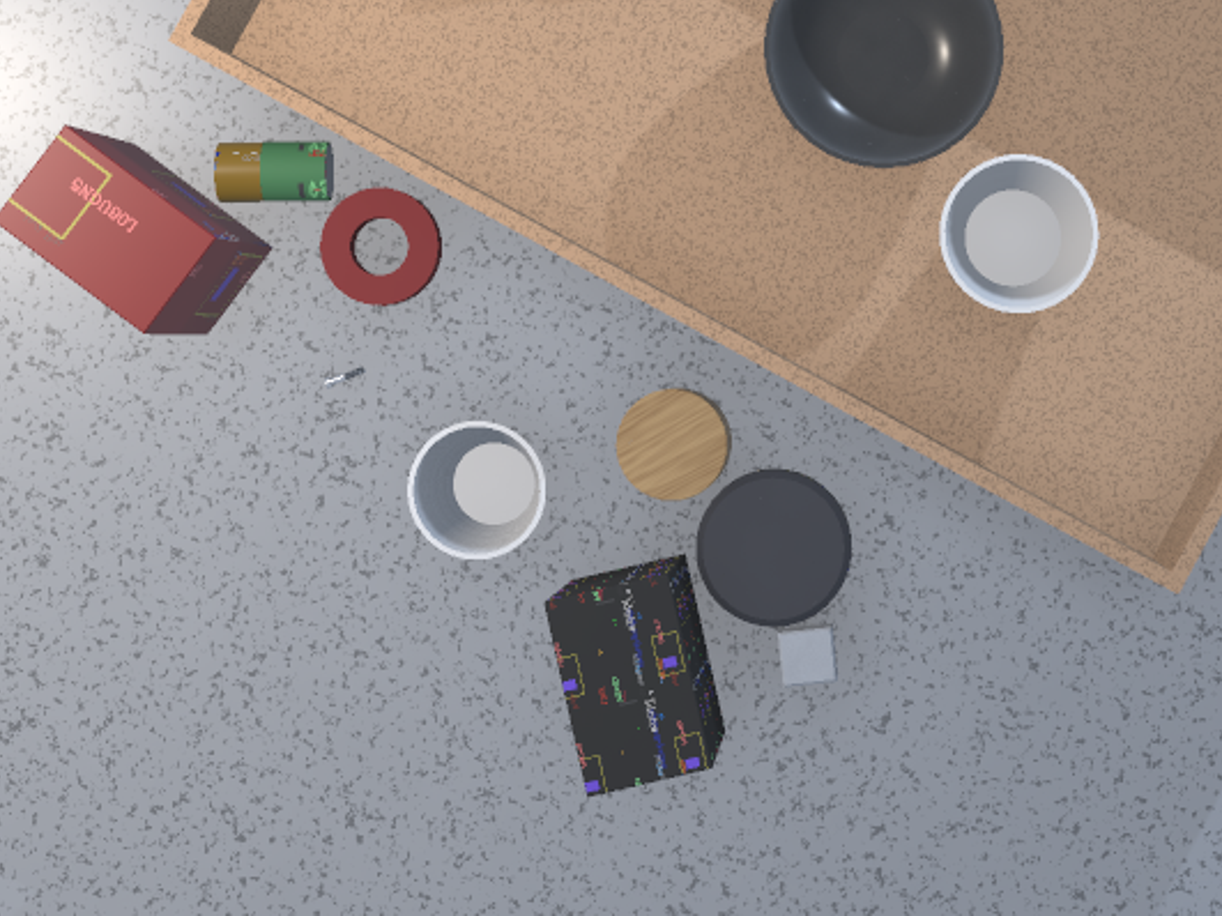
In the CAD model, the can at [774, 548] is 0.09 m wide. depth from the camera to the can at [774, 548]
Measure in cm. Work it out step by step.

Physical size ~ 9.0 cm (your figure)
Edge pixels: (696, 547), (850, 547)
Apparent size = 850 - 696 = 154 px
Focal length ~ 3430 px
Depth = focal length * physical size / apparent size = 3430 * 9.0 / 154 = 200.5 cm
